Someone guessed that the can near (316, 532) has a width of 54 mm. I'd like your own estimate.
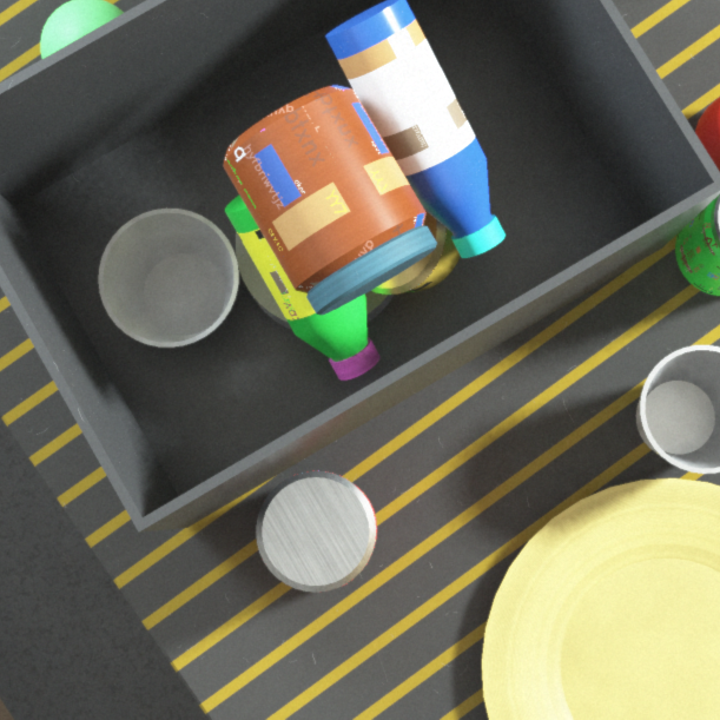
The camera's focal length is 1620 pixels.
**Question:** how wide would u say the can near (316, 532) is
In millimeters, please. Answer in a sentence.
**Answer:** The width of the can near (316, 532) is 73 mm.

